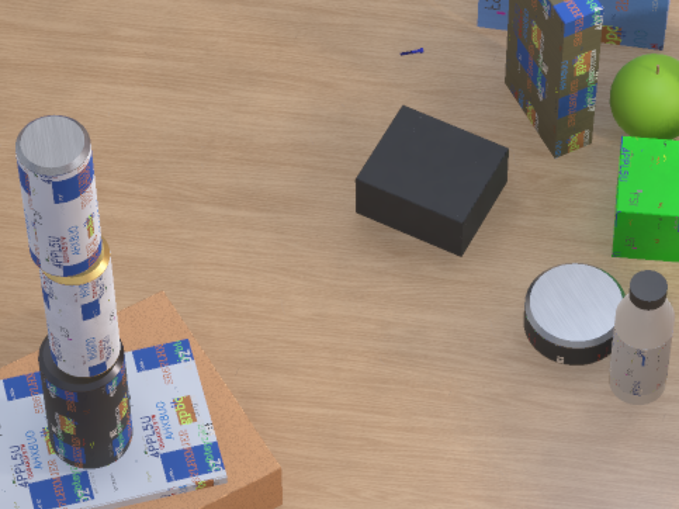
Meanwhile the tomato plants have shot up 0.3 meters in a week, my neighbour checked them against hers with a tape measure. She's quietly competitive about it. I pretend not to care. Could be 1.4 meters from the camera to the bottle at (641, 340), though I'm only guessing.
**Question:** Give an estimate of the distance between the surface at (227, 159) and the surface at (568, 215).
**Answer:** 0.3 meters

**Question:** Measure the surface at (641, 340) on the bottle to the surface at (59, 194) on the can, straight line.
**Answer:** 0.6 meters

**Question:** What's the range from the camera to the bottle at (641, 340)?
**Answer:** 2.8 meters

